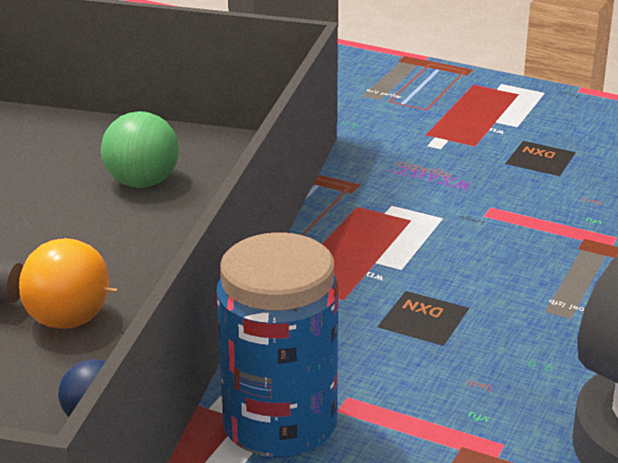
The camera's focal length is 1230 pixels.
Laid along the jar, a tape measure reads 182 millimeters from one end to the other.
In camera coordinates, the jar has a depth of 949 millimeters.
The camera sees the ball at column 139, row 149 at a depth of 1336 millimeters.
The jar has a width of 93 millimeters.
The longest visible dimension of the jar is 182 millimeters.
